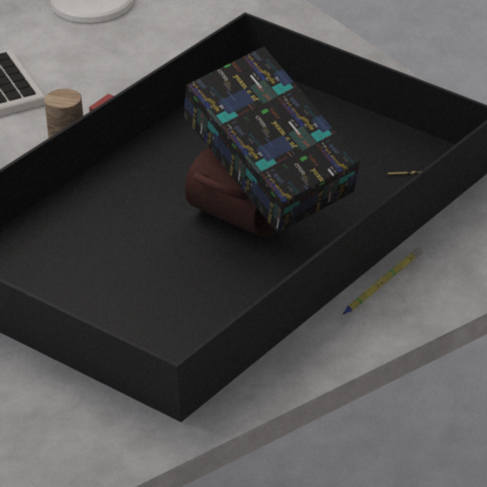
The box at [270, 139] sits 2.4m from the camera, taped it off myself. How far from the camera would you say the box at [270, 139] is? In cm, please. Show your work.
Depth ≈ 240.0 cm (given)
Answer: 240.0 cm
